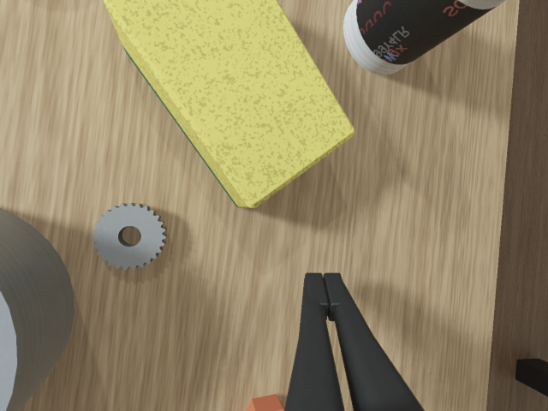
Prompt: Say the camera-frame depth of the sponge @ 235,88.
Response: 12.5 centimeters

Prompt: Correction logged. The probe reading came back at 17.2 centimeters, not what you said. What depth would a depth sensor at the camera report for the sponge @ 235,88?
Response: 17.2 centimeters

